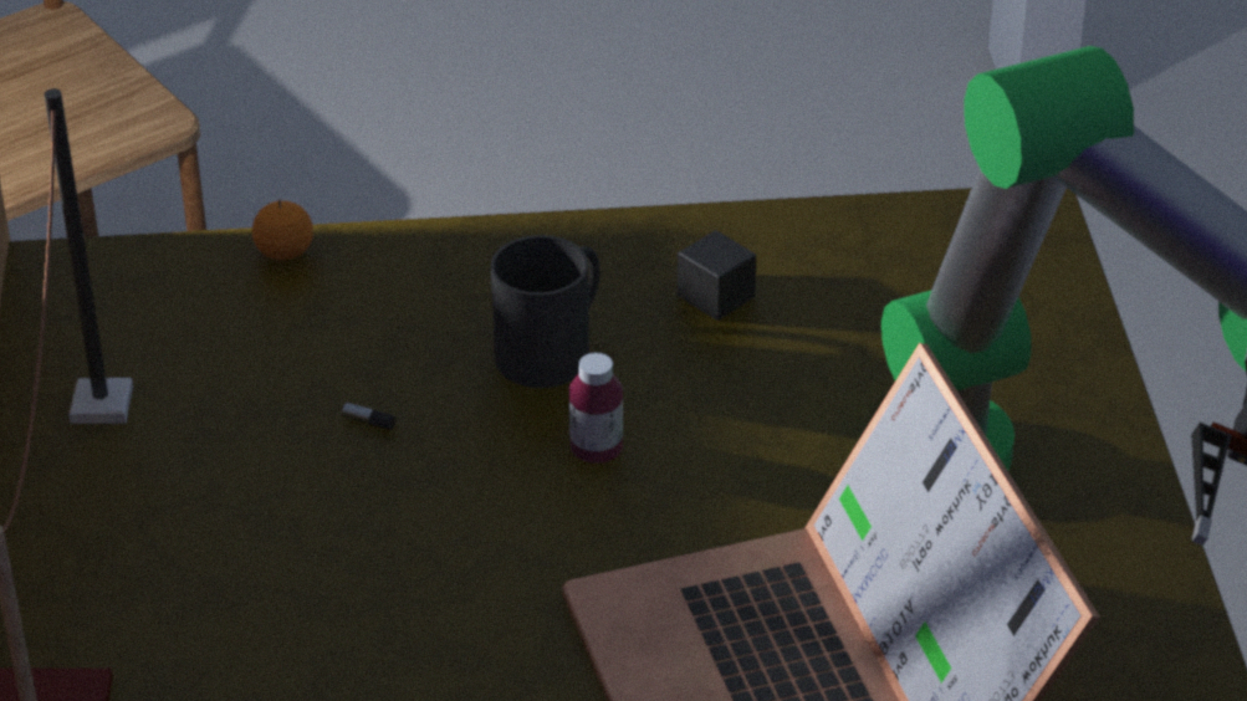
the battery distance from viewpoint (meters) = 2.63
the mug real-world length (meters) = 0.14
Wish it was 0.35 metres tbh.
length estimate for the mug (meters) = 0.14
